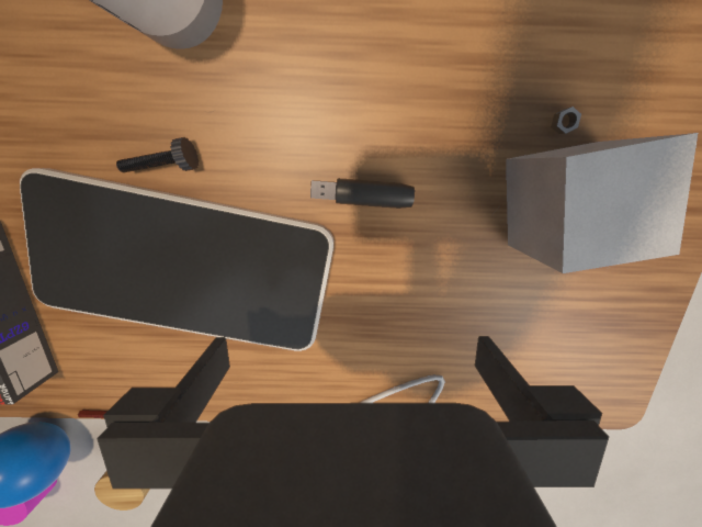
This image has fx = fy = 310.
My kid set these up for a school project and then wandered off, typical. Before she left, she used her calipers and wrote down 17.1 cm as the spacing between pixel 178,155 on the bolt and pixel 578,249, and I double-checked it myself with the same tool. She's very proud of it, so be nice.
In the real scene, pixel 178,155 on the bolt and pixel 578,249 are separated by 17.1 cm, point to point.
